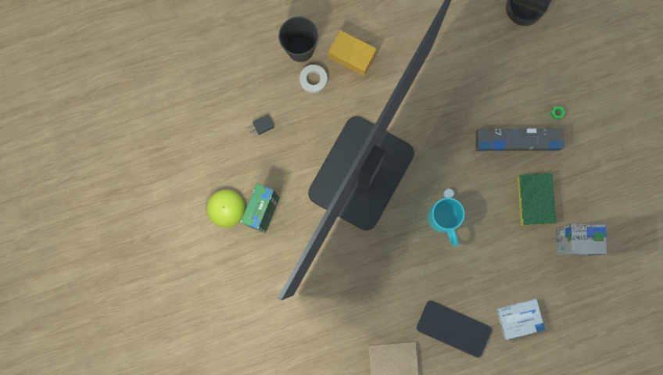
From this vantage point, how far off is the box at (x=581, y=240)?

1.75 m

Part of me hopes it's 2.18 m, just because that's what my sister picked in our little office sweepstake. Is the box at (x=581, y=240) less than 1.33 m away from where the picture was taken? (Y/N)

N

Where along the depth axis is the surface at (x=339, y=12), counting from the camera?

1.94 m

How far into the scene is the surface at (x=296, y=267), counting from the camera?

1.43 m

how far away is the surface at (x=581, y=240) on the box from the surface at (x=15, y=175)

1.24 m

